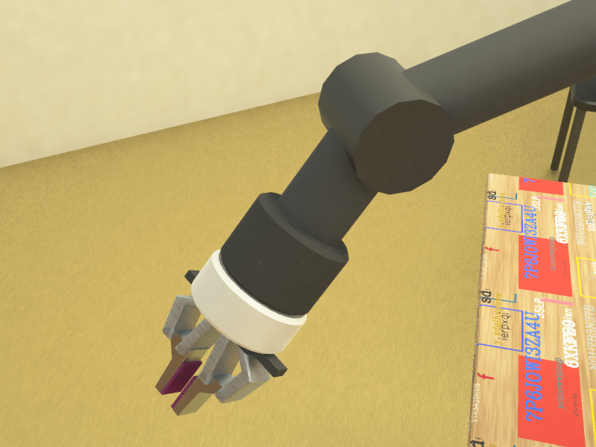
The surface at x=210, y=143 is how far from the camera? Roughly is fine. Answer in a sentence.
In camera coordinates, the surface at x=210, y=143 has a depth of 2.68 meters.

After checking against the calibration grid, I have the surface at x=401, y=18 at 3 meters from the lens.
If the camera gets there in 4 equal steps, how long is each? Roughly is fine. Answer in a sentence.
Going by the figure you gave, it's 0.75 meters.

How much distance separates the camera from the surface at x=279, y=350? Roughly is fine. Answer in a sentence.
The surface at x=279, y=350 is at a depth of 0.4 meters.

